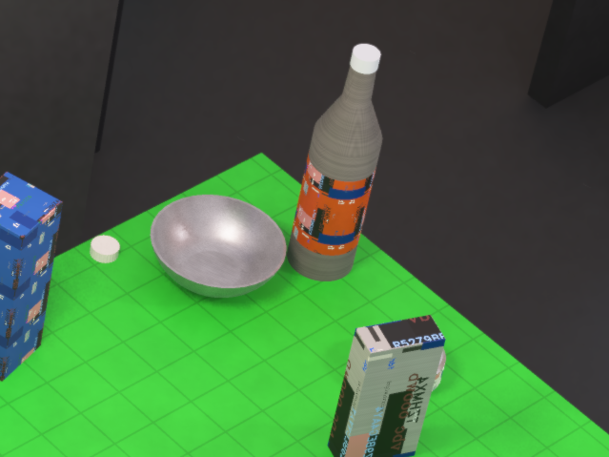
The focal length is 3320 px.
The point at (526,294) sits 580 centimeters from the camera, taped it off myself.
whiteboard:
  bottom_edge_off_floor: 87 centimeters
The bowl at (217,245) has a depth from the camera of 442 centimeters.
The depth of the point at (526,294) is 580 centimeters.
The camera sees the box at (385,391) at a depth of 408 centimeters.
